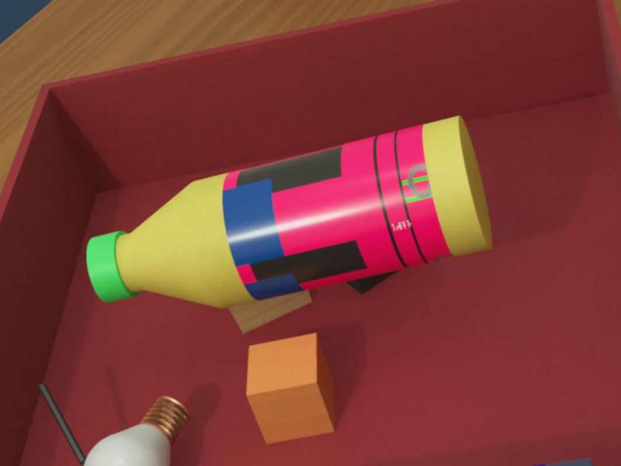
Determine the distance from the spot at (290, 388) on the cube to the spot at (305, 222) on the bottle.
6.8 centimetres
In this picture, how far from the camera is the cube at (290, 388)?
53.1 centimetres
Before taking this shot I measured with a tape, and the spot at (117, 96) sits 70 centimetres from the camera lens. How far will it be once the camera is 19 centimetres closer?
51 centimetres
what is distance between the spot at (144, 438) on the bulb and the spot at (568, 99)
30.1 centimetres
